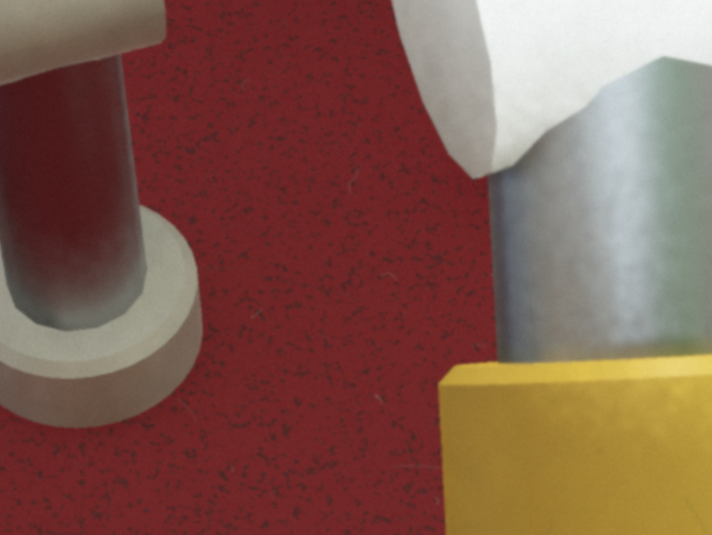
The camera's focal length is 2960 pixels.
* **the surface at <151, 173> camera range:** 1082 mm
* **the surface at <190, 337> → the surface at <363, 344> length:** 62 mm
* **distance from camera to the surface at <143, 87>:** 1111 mm
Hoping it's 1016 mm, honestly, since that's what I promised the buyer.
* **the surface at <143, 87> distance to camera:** 1111 mm
